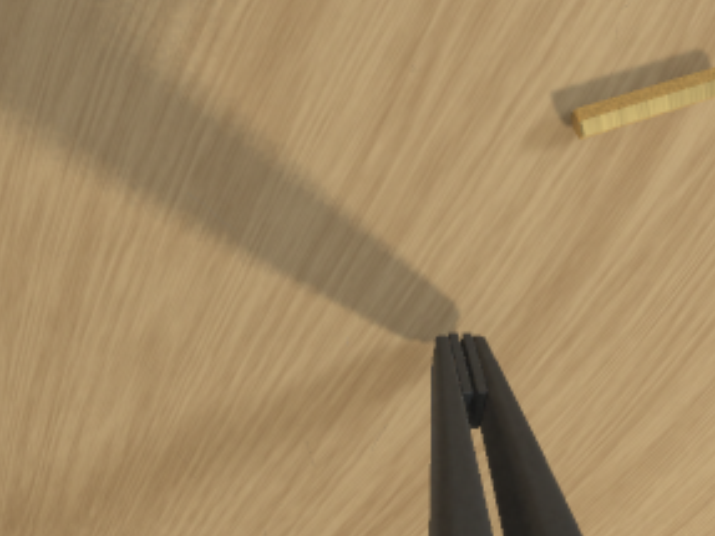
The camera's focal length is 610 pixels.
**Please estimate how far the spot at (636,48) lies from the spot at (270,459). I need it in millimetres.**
148

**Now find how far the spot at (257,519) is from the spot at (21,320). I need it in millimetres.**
99

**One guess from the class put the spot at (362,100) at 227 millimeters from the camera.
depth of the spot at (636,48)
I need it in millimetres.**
119

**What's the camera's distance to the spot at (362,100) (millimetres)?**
124

